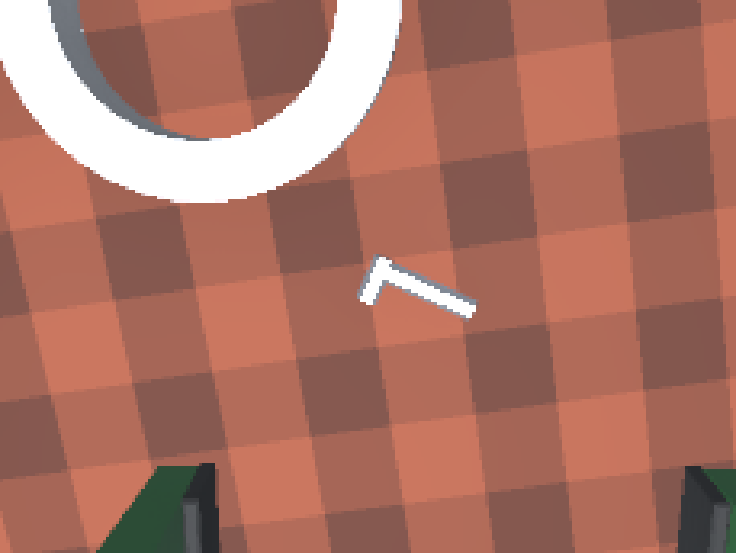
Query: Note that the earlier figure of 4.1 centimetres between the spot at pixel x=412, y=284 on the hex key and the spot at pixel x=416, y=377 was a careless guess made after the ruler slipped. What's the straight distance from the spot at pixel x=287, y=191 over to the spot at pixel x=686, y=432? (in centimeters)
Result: 14.3
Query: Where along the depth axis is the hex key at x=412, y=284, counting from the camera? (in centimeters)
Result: 27.7
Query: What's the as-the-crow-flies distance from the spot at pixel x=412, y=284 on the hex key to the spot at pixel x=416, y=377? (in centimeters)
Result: 3.1
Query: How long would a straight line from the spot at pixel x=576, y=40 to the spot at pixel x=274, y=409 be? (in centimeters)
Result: 14.2
